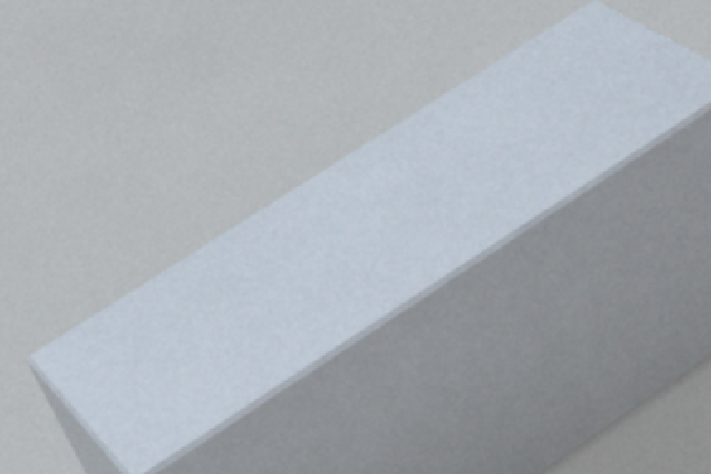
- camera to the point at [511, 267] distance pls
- Roughly 186 millimeters
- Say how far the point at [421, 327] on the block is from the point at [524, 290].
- Roughly 12 millimeters
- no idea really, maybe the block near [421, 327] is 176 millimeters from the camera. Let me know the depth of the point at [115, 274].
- Roughly 246 millimeters
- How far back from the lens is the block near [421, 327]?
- Roughly 183 millimeters
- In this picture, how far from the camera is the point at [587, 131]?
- Roughly 193 millimeters
